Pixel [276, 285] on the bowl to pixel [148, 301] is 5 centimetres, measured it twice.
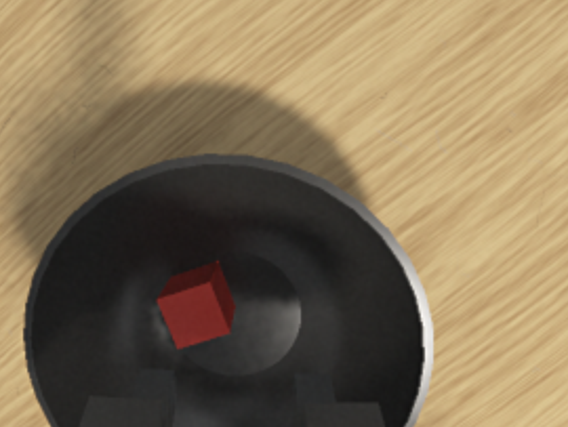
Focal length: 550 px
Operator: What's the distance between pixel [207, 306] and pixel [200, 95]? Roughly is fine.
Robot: 8 centimetres
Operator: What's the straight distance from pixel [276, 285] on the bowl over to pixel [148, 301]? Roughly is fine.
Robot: 5 centimetres
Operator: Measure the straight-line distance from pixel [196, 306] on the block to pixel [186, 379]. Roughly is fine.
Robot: 5 centimetres
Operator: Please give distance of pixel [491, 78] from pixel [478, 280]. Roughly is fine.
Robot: 8 centimetres
